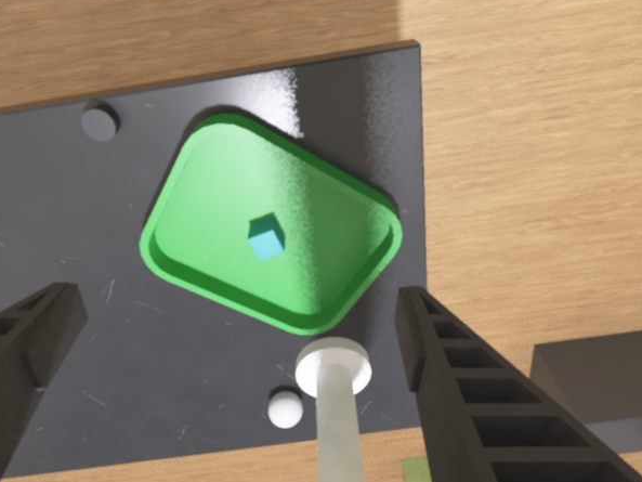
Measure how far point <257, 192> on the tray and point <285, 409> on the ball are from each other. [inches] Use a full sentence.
The direct distance between point <257, 192> on the tray and point <285, 409> on the ball works out to 11 in.
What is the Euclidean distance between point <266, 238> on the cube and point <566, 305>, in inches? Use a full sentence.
The segment joining point <266, 238> on the cube and point <566, 305> has a length of 49.8 in.
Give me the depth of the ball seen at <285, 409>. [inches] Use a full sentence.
The depth of the ball seen at <285, 409> is 21.6 in.
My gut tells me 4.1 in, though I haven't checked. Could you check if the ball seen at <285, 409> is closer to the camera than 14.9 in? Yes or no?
no
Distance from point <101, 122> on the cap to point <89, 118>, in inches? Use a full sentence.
Measured in 3D, the distance from point <101, 122> on the cap to point <89, 118> is 0.4 in.
